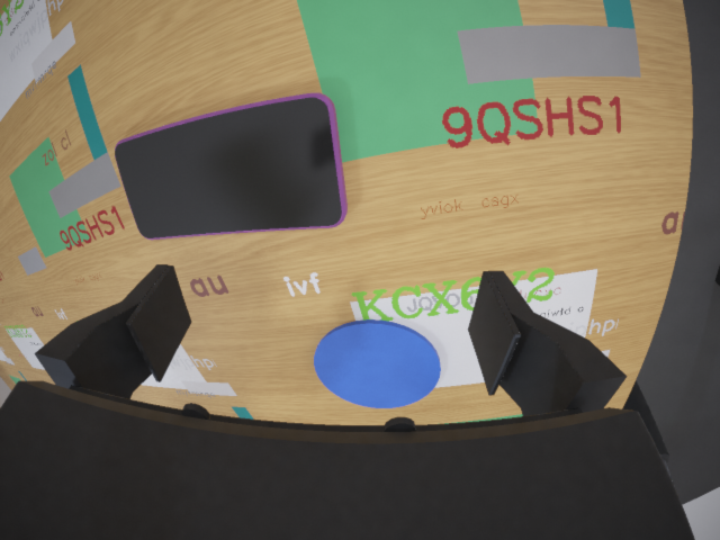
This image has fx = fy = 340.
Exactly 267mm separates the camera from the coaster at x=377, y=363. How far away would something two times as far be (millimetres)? 534mm.
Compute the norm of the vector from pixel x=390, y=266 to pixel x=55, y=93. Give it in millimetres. 310mm.
